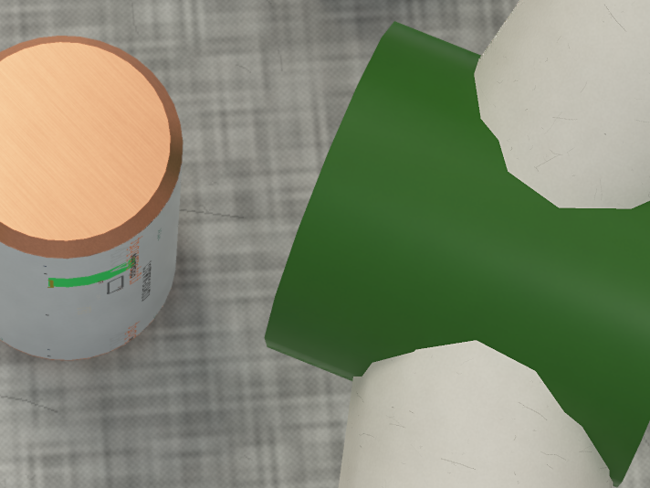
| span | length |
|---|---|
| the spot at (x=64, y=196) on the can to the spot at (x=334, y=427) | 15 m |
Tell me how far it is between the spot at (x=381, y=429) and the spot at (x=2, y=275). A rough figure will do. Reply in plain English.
It comes to 24 centimetres.
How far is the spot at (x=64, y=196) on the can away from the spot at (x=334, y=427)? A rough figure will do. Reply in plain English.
It looks closer to 15 centimetres, so I'd double-check that 15 m.
